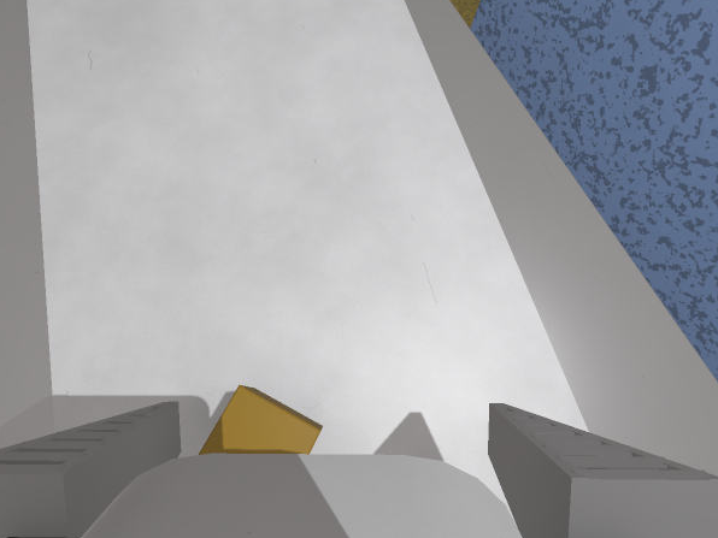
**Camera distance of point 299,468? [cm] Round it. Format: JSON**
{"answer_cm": 7}

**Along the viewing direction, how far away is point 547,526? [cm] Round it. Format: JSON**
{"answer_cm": 10}

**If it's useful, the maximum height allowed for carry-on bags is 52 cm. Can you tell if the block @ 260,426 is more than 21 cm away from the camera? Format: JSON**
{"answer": false}

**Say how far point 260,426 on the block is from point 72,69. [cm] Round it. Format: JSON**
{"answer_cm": 24}

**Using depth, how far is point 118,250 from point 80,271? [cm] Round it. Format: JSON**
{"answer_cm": 2}

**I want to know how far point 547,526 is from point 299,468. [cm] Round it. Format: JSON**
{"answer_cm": 6}

